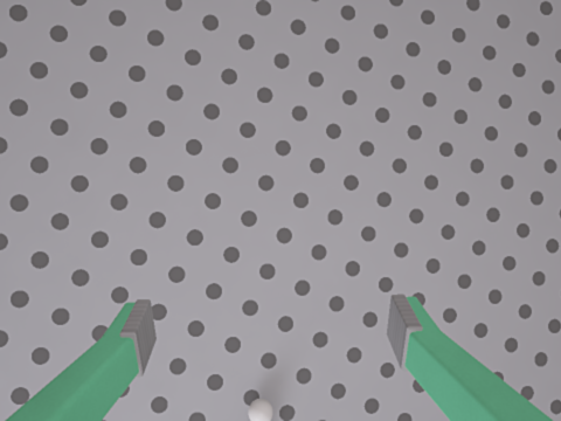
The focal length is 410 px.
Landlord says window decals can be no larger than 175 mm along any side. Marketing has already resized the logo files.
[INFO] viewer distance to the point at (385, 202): 380 mm
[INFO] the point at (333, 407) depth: 369 mm
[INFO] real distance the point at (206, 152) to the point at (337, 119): 123 mm
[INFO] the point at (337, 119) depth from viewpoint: 374 mm
